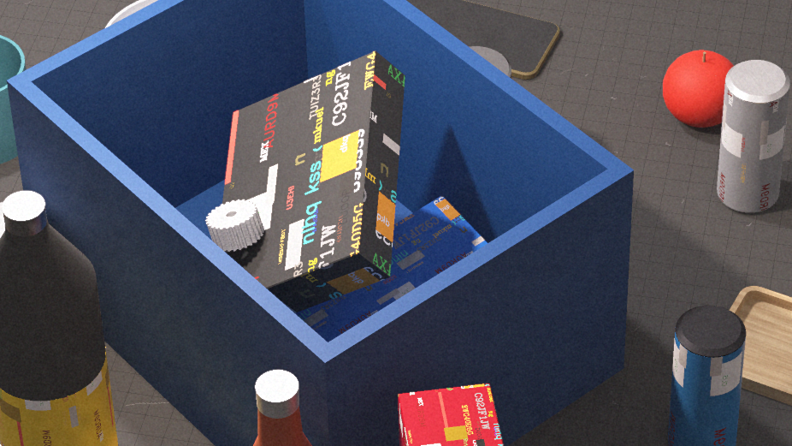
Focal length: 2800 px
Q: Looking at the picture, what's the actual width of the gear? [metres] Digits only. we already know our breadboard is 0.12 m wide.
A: 0.04
